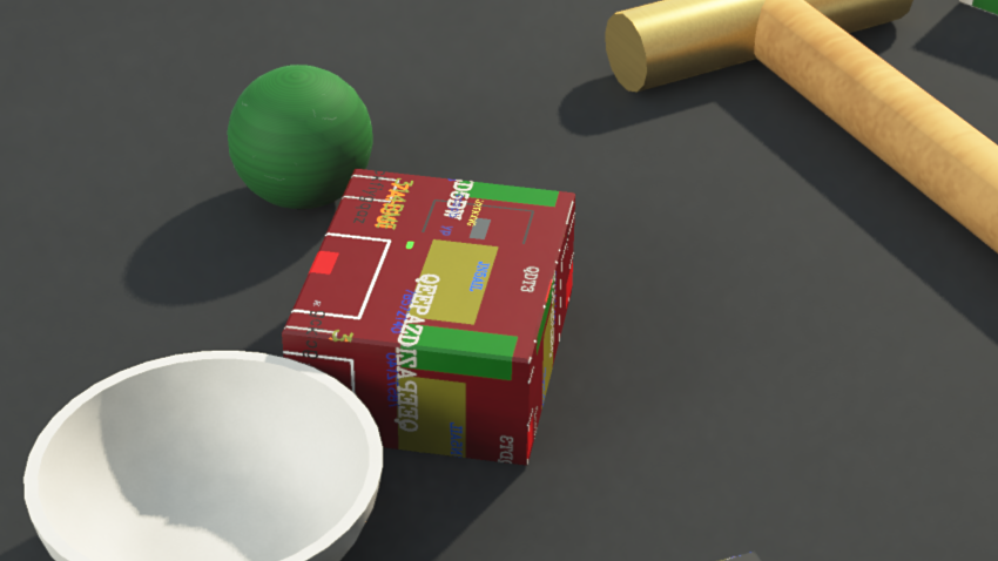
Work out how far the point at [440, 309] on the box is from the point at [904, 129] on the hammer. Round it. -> 0.18 m or so.
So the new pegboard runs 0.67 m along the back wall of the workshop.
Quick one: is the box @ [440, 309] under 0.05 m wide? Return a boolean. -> False
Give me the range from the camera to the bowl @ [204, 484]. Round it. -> It's roughly 0.47 m from the lens.
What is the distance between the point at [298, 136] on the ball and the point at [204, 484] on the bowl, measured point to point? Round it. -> roughly 0.12 m
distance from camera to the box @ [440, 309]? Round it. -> The camera is 0.47 m from the box @ [440, 309].
